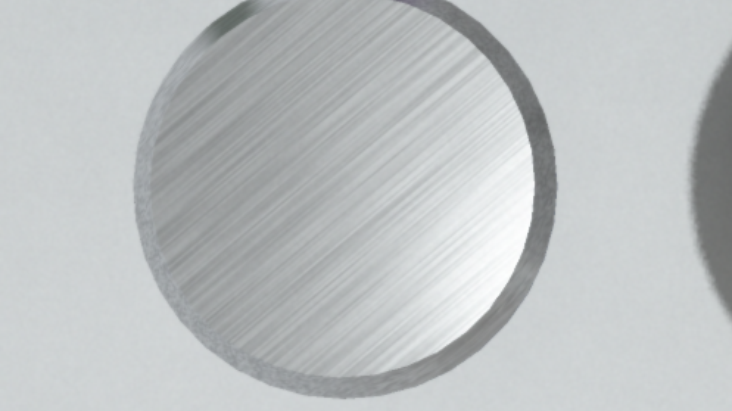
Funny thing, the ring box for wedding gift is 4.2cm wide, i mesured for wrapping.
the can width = 7.3cm
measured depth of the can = 23.9cm
